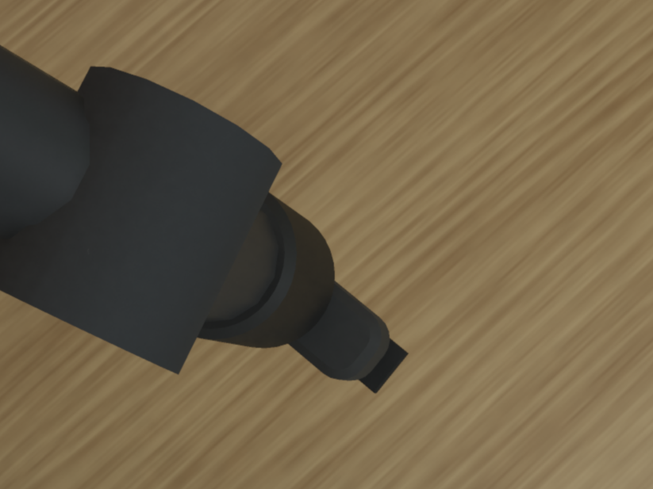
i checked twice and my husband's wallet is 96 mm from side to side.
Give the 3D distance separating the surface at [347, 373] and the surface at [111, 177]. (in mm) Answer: 174 mm
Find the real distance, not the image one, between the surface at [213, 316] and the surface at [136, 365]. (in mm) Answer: 325 mm
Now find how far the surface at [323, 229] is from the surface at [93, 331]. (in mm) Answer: 408 mm
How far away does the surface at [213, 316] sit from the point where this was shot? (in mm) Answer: 355 mm
